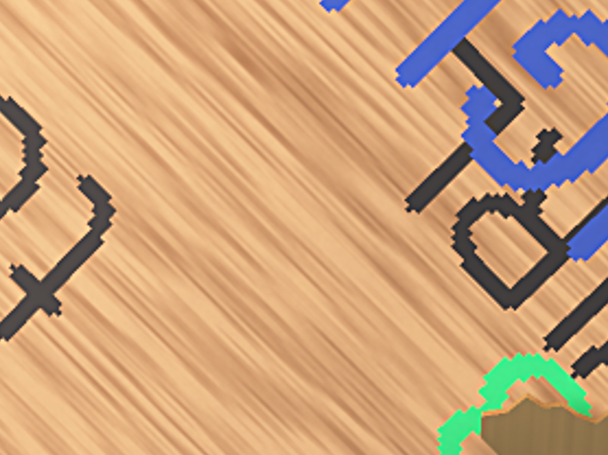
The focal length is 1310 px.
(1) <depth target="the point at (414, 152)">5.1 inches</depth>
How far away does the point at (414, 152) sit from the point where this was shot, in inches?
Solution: 5.1 inches
